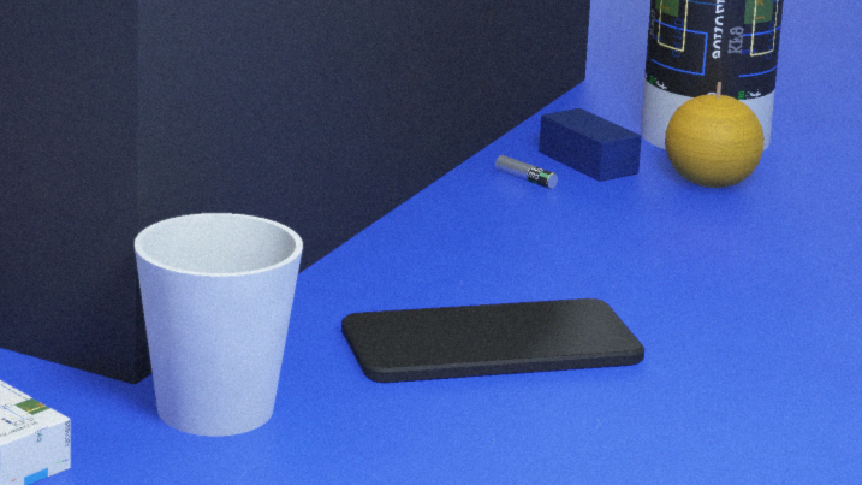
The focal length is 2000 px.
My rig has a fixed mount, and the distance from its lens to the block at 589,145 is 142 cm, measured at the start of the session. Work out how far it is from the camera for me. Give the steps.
Depth ≈ 142.0 cm (from the question)
So the depth is 142.0 cm.
